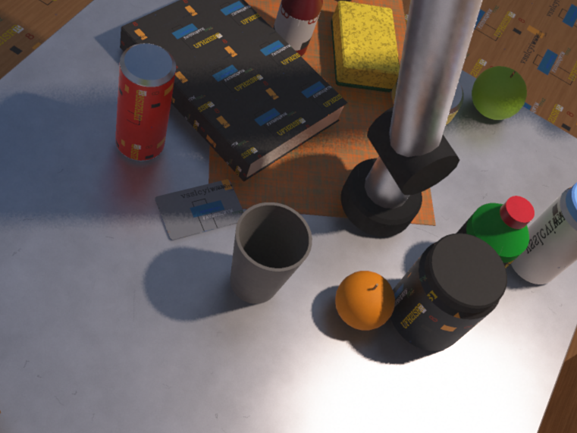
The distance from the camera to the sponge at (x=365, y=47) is 92.7 centimetres.
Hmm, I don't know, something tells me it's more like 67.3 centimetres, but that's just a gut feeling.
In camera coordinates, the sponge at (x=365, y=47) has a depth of 92.7 centimetres.
